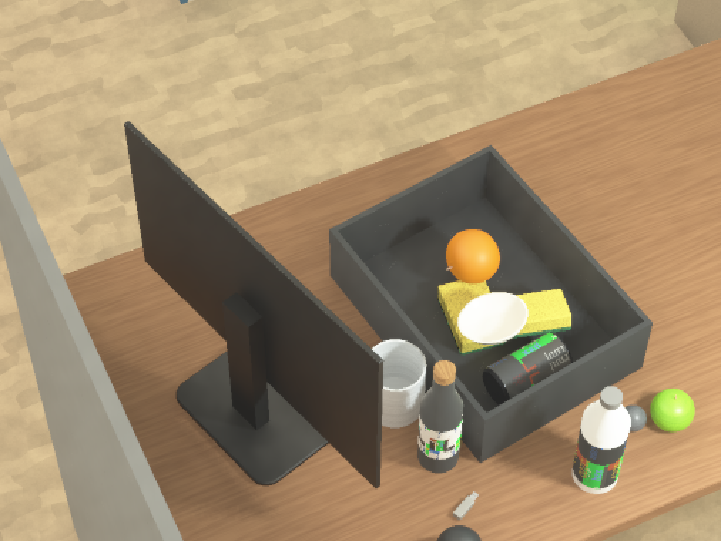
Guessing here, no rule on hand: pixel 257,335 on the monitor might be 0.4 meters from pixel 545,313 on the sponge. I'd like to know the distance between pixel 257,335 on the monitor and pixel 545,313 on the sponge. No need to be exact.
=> ~0.5 meters.
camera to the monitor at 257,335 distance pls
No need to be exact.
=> ~2.5 meters.
